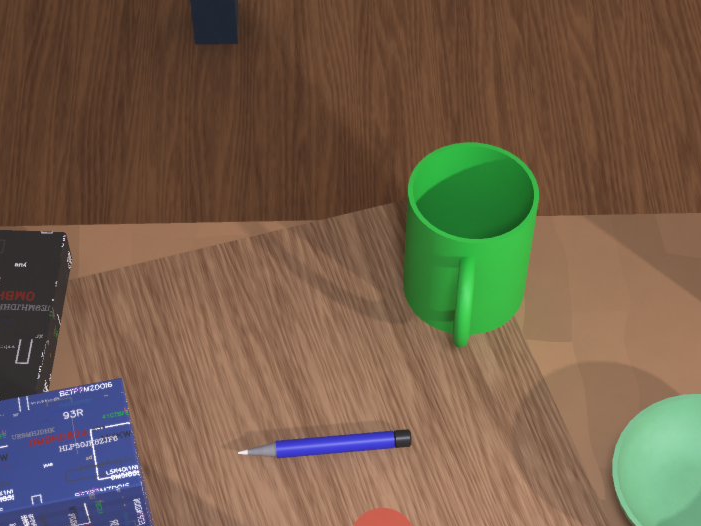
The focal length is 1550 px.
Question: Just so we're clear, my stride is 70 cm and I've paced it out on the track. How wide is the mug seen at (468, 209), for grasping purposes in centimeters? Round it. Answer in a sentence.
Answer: Measured across, the mug seen at (468, 209) comes to 8 cm.

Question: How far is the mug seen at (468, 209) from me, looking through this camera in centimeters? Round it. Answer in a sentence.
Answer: Measured from the camera, the mug seen at (468, 209) is 100 cm away.

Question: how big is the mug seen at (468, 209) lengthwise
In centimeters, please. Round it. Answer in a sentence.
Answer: The true length of the mug seen at (468, 209), not its pixel size, is 13 cm.

